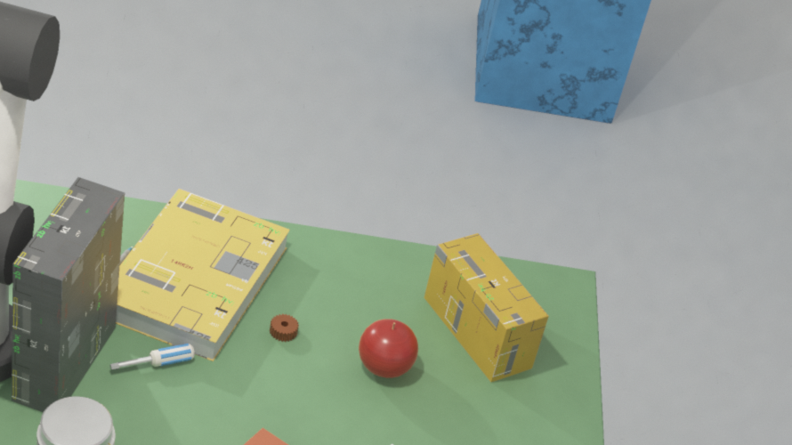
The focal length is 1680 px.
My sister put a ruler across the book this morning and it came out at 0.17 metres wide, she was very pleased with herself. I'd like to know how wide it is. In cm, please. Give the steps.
True size = 17.0 cm (given)
No estimate is needed, so the answer is 17.0 cm.
